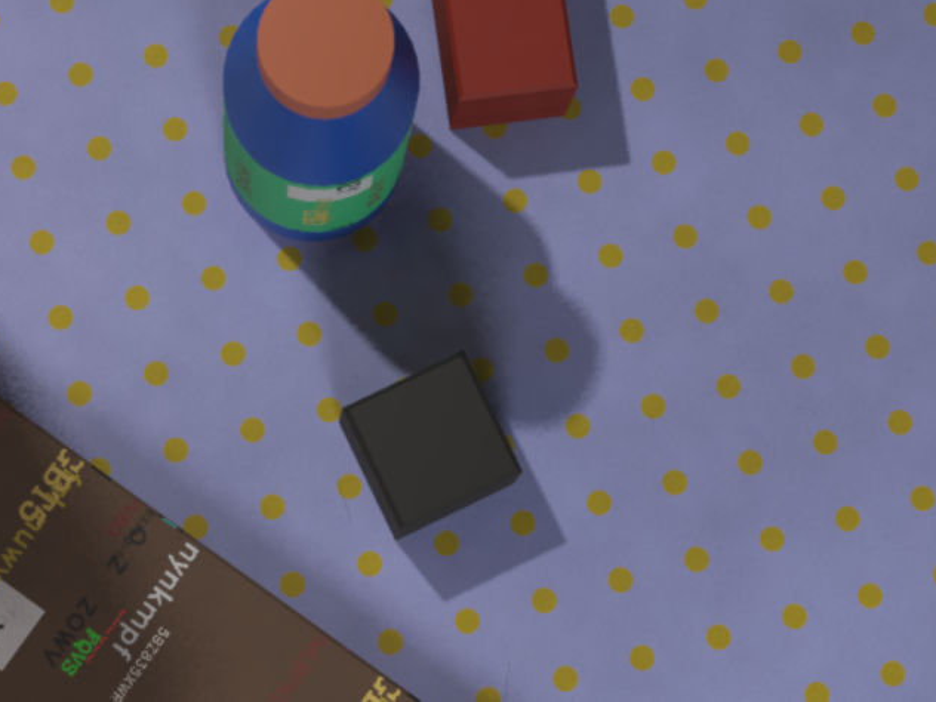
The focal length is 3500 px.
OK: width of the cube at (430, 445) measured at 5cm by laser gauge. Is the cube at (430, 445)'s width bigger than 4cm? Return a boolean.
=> true
